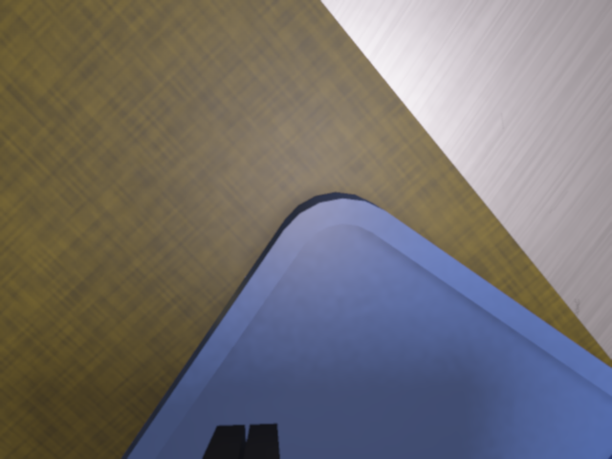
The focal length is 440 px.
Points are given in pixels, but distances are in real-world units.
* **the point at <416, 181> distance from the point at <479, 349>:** 4.3 cm
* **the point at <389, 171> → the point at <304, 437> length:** 6.7 cm
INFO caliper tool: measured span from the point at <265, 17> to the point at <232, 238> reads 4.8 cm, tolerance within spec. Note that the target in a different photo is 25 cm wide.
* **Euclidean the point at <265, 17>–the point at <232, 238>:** 4.8 cm
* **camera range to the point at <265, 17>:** 9.2 cm
